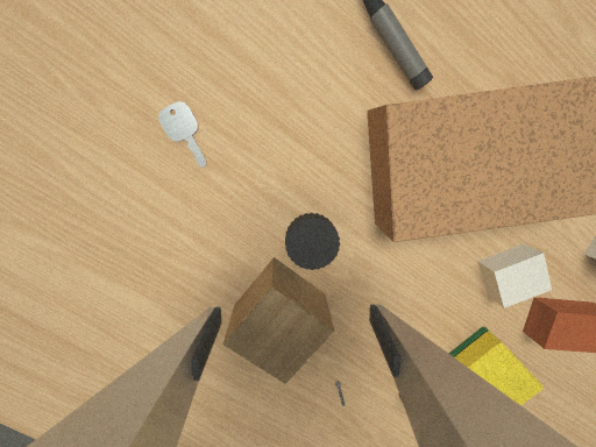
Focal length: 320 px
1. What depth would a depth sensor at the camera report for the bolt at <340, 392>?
0.288 m.
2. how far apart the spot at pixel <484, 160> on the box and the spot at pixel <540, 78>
0.093 m.
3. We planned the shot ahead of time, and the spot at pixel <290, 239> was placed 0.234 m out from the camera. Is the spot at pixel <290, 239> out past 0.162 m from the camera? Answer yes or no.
Yes.
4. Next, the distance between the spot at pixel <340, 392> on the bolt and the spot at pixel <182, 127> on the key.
0.256 m.
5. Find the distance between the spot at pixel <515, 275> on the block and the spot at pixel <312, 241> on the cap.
0.156 m.
